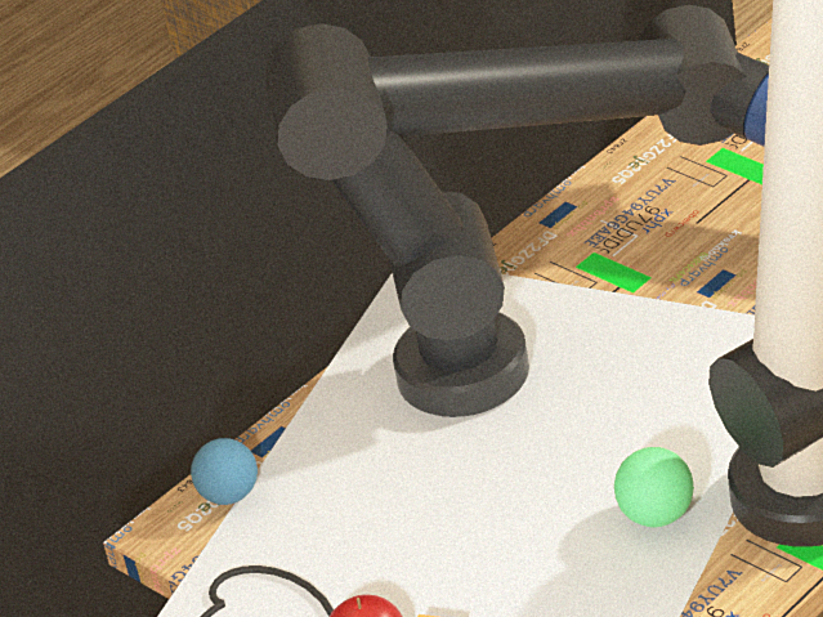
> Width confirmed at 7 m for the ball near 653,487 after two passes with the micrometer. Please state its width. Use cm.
That 7 m doesn't fit this picture. I'd estimate 7 centimetres.
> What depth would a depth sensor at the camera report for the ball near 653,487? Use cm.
Around 260 centimetres
